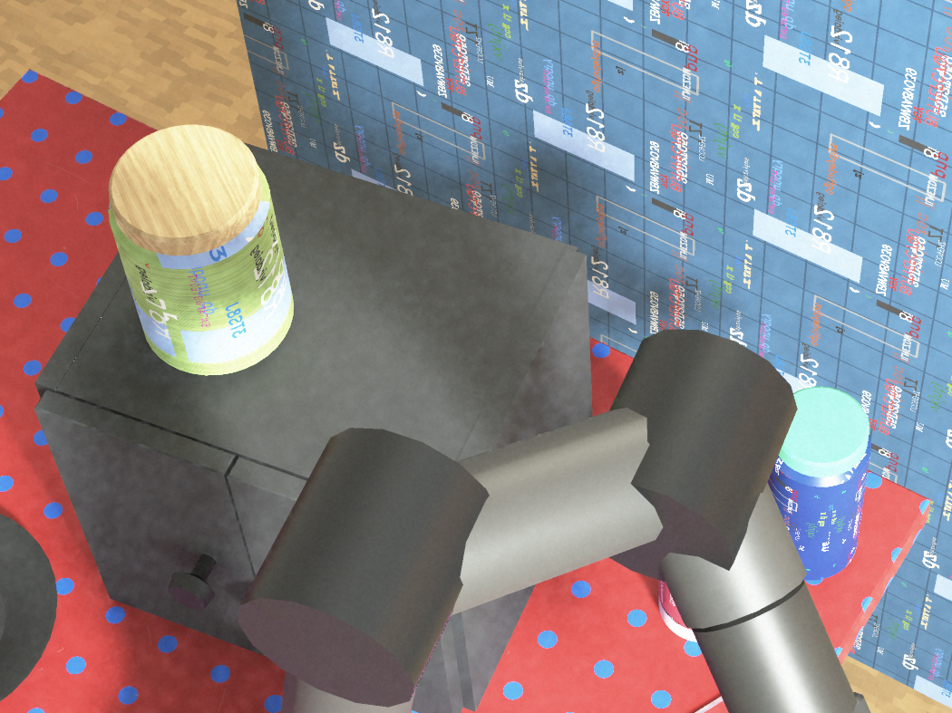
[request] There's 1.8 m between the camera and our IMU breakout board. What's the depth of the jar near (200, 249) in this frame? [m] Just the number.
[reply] 1.23
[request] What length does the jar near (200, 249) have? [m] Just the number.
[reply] 0.14
